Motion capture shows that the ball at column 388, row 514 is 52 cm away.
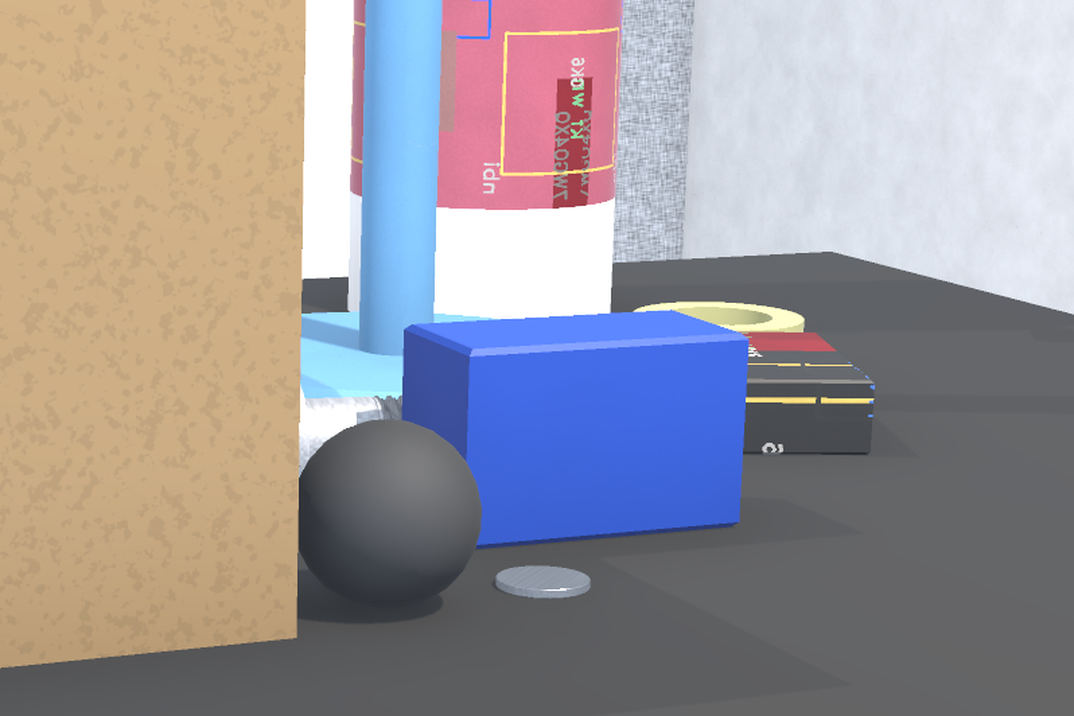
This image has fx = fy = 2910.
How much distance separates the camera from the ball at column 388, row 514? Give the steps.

Depth ≈ 52.0 cm (from the question)
There's nothing to calculate: the depth is 52.0 cm.
